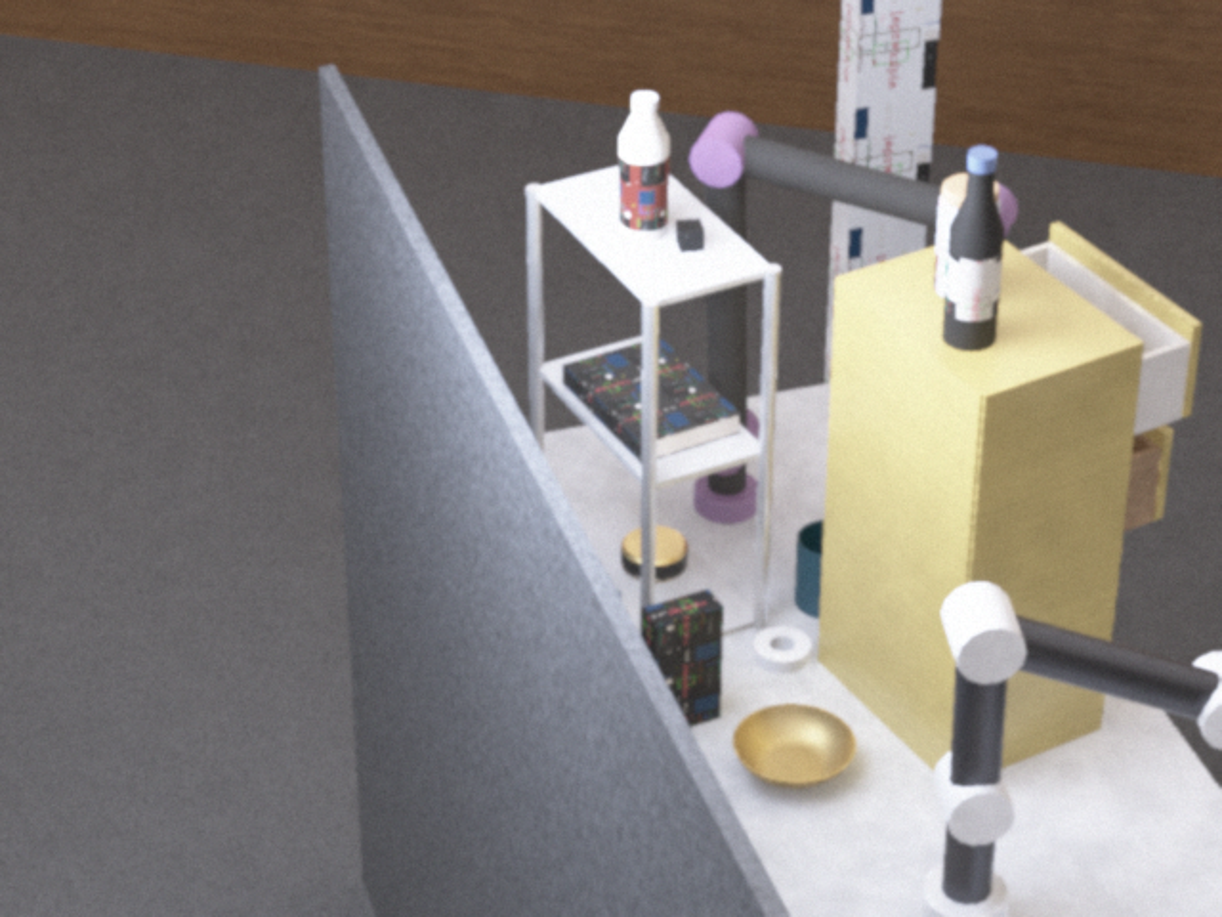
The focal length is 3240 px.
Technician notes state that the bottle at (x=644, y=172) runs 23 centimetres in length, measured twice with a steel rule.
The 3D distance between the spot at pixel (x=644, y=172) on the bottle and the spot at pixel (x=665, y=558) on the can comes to 71 centimetres.
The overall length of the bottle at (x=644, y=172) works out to 23 centimetres.
